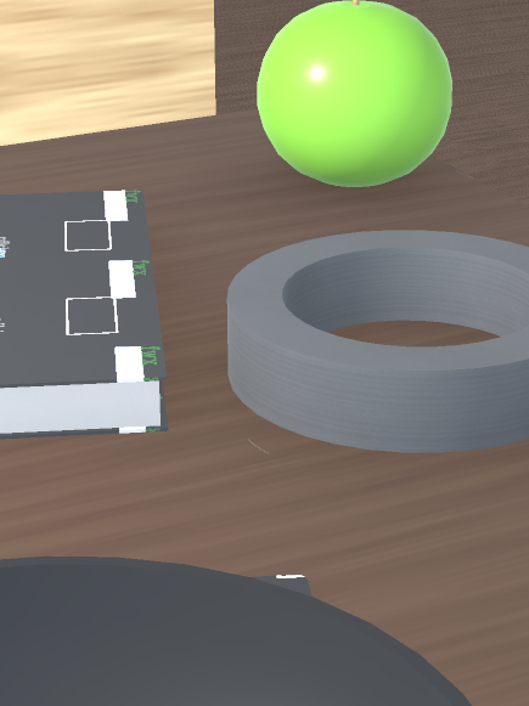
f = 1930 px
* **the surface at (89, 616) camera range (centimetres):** 36
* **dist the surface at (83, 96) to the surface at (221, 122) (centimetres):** 15
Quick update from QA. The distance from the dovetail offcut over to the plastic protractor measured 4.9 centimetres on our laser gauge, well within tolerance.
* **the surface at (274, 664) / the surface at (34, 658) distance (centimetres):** 5
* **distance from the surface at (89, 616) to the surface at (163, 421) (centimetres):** 17
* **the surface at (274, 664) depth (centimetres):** 35
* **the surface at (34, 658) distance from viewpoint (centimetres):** 36
